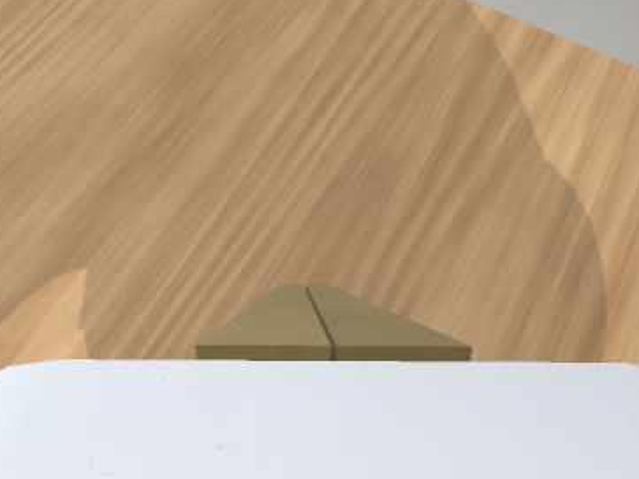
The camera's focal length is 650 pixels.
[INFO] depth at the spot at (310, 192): 159 mm
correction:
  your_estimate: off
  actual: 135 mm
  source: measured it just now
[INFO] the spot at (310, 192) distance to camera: 135 mm
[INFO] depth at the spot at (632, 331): 128 mm
